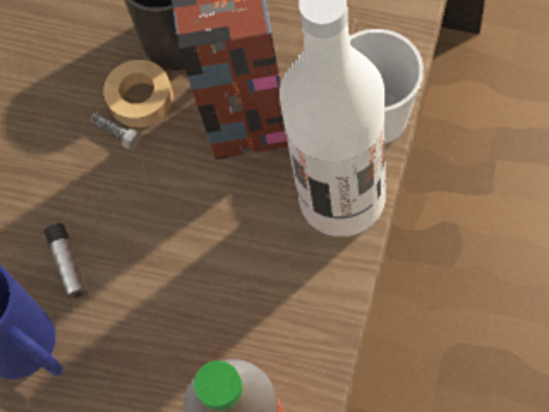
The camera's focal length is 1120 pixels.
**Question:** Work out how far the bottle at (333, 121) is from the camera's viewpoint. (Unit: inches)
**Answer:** about 31 inches

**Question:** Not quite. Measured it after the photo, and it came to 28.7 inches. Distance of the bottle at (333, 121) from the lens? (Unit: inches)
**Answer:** 28.7 inches

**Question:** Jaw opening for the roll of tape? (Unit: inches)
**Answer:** about 2.1 inches

